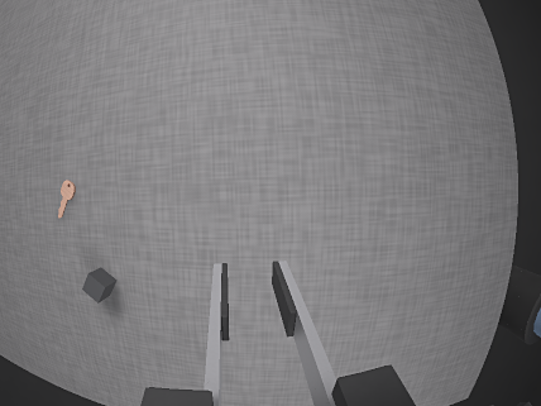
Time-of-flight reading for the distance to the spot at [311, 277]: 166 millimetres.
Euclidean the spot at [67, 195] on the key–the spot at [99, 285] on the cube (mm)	74
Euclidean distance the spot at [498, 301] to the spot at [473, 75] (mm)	189
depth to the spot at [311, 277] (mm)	166
